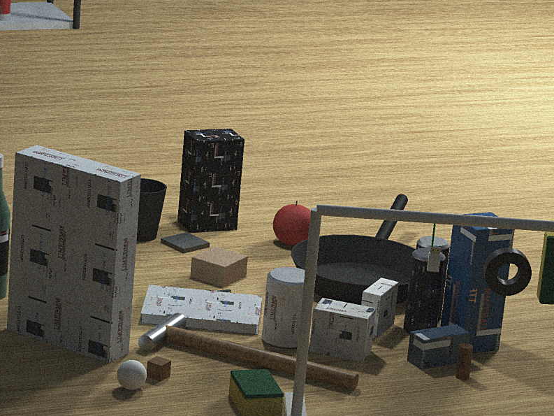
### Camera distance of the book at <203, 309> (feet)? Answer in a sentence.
The book at <203, 309> has a depth from the camera of 10.8 ft.

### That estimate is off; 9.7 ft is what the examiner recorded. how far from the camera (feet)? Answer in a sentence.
Along the camera's viewing axis, the book at <203, 309> is 9.7 ft out.

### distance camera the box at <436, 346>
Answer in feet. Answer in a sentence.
The depth of the box at <436, 346> is 9.4 ft.

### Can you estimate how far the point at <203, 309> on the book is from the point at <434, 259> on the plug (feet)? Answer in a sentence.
The 3D distance between the point at <434, 259> on the plug and the point at <203, 309> on the book comes to 1.6 ft.

